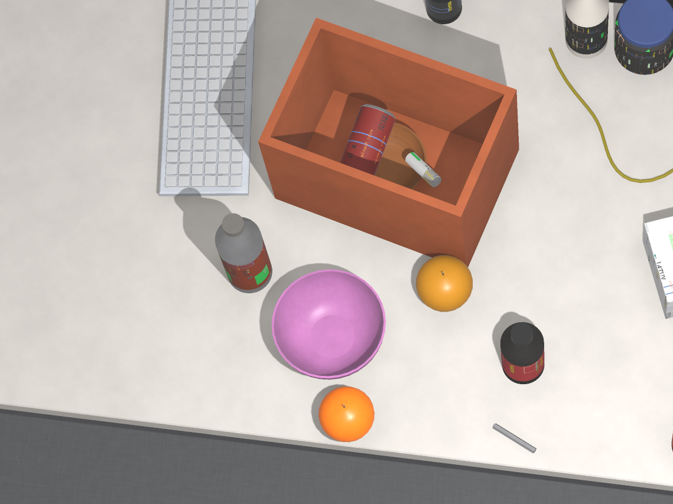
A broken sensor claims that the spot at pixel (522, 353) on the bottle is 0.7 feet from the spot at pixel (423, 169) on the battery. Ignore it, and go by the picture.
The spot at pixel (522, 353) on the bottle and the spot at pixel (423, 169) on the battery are 1.1 feet apart.
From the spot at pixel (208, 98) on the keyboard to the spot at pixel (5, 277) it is 1.3 feet.
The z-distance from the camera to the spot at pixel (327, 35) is 11.6 feet.
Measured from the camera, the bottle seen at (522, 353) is 11.3 feet away.
